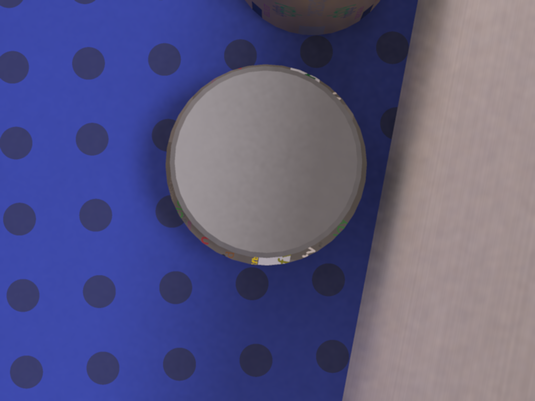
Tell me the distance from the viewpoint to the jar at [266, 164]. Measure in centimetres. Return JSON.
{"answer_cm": 46.3}

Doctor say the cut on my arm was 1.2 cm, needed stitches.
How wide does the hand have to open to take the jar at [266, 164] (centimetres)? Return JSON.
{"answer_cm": 7.8}

